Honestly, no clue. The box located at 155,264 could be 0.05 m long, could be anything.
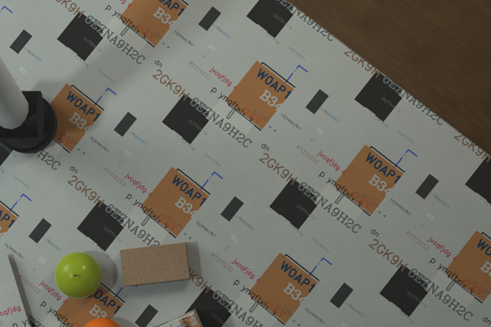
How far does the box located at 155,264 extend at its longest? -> 0.09 m
